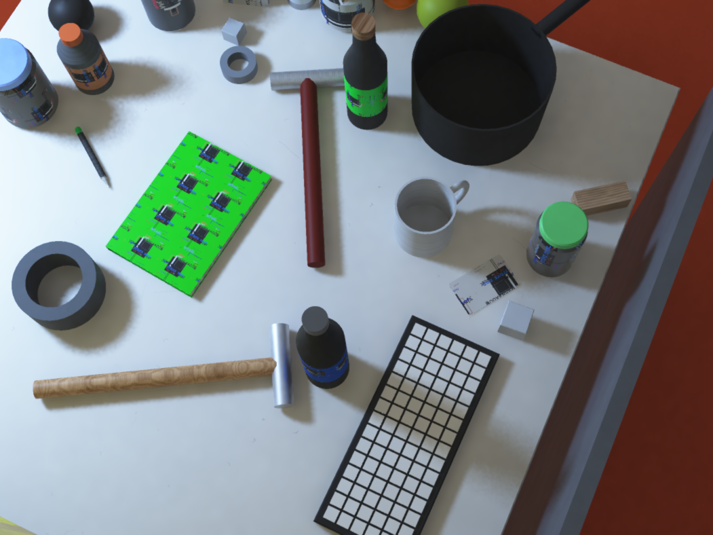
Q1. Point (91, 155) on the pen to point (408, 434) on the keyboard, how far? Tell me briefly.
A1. I get 2 feet.

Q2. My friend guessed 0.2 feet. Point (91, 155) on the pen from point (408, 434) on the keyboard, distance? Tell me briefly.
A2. Straight line: 2 feet.

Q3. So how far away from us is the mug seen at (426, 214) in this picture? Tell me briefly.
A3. Looks like 4.5 feet.

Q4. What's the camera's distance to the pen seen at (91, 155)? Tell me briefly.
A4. The pen seen at (91, 155) sits about 4.6 feet away.

